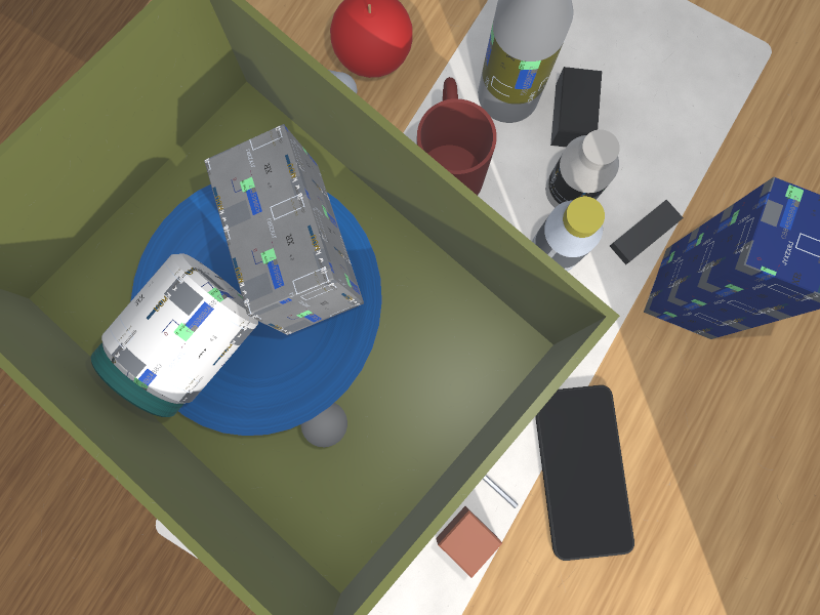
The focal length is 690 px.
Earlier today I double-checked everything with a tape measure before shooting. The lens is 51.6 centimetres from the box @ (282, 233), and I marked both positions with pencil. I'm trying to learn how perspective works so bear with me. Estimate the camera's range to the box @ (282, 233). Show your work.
Distance from the camera = 51.6 cm (your figure)
No estimate is needed, so the answer is 51.6 cm.
